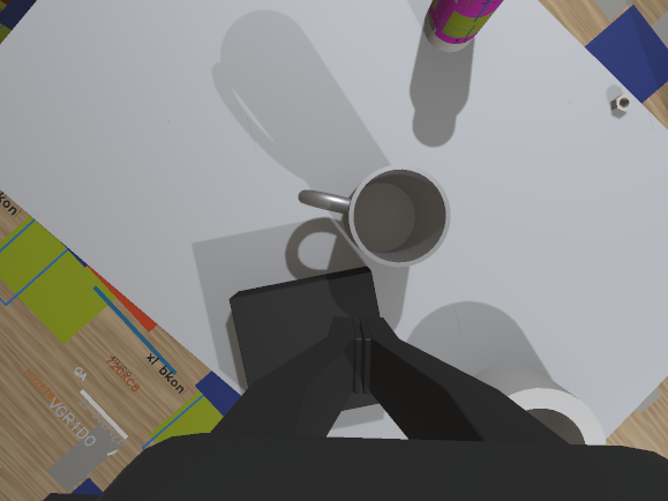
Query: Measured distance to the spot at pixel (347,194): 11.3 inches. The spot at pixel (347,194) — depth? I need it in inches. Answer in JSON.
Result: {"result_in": 11.3}
